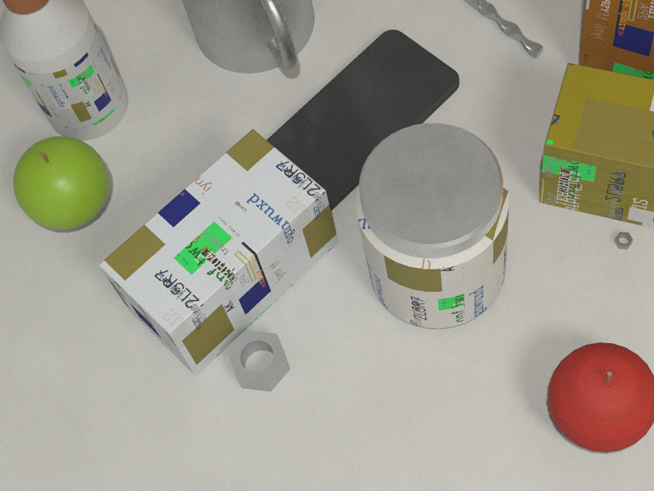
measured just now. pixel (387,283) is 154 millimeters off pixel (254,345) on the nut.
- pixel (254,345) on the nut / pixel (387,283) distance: 154 millimeters
